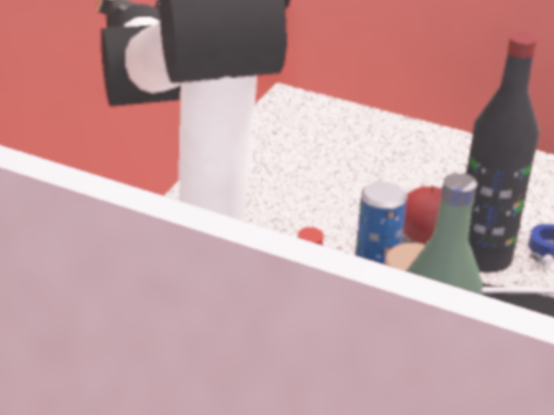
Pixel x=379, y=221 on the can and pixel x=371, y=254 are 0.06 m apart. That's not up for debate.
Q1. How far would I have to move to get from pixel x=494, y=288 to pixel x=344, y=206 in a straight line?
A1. 0.3 m

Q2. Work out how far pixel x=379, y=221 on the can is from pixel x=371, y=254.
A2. 0.06 m

